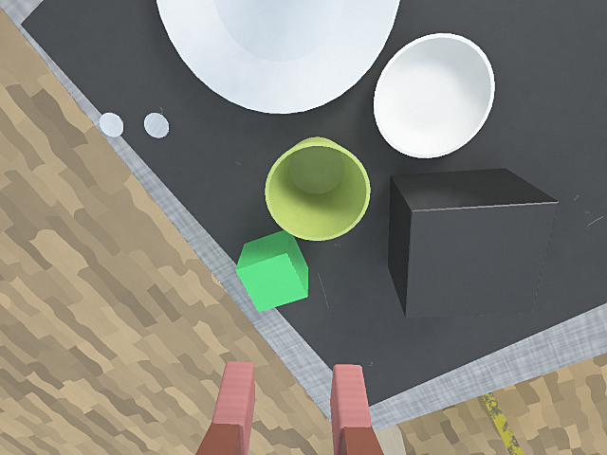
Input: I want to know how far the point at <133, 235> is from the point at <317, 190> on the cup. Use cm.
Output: 125.9
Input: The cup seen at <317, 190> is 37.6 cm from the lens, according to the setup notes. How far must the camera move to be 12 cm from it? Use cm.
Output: 25.6
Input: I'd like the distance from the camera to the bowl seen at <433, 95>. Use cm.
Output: 33.4
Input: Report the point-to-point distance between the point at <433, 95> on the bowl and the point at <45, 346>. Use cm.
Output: 199.3
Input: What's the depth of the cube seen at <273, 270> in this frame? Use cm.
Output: 36
